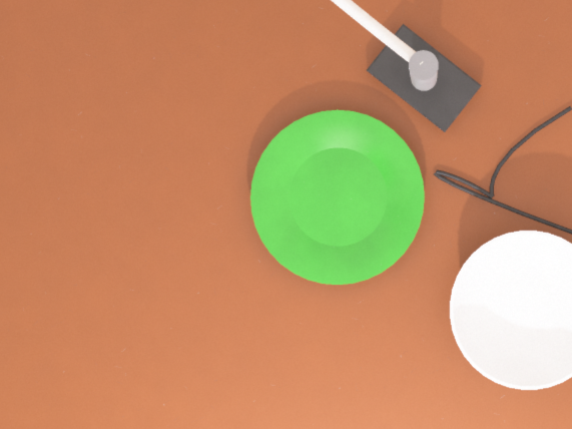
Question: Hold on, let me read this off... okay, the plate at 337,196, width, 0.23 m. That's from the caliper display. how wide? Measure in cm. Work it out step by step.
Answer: True span = 23.0 cm (given)
There's nothing to calculate: the width is 23.0 cm.
